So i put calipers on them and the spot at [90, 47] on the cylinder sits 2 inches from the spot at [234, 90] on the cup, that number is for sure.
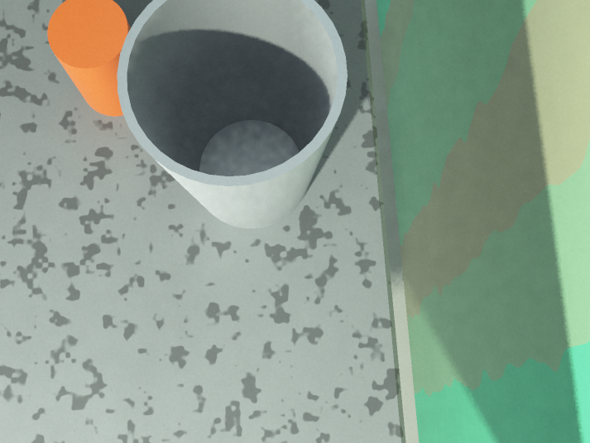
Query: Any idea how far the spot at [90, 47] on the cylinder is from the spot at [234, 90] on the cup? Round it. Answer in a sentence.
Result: A string stretched from the spot at [90, 47] on the cylinder to the spot at [234, 90] on the cup would measure 2 inches.
